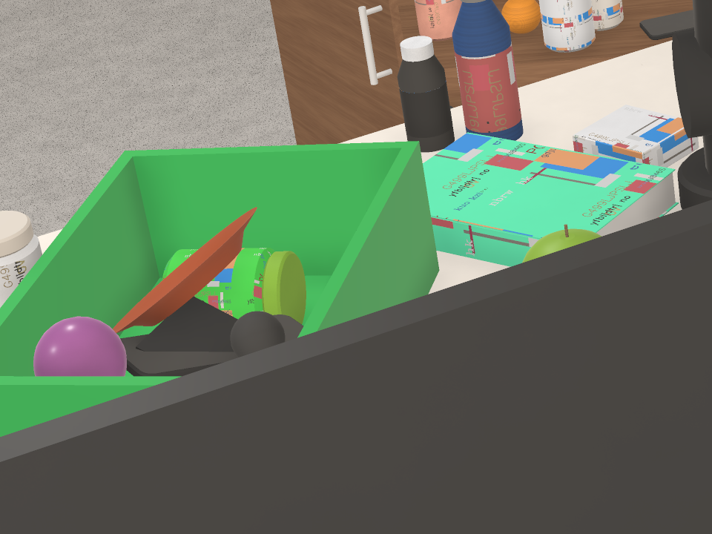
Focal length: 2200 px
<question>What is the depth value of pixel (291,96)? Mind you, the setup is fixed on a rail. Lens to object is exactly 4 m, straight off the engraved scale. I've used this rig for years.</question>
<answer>4 m</answer>
